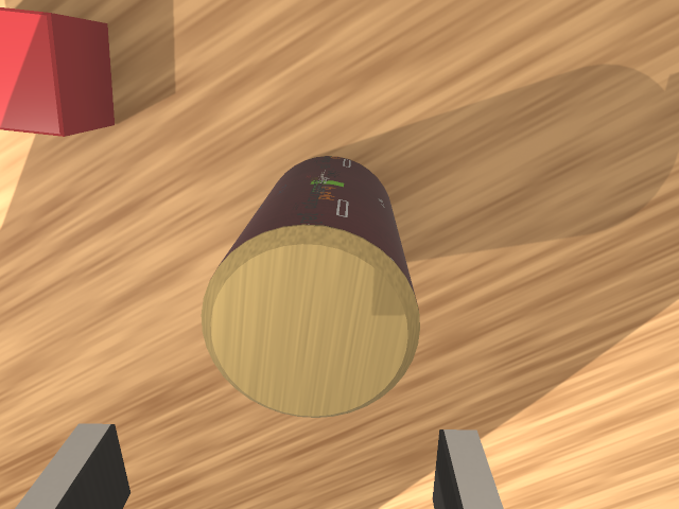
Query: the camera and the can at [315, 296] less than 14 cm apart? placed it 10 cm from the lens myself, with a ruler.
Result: Yes
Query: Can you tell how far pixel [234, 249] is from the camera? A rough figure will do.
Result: Around 10 cm
